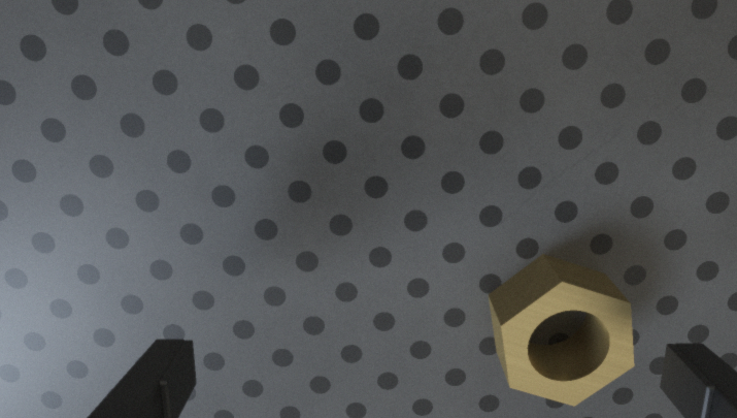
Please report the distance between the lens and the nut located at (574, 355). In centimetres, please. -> About 12.9 cm
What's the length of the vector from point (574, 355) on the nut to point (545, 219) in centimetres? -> About 3.1 cm
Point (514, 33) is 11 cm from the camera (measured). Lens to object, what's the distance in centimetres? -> 11 cm
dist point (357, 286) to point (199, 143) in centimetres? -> About 4.3 cm
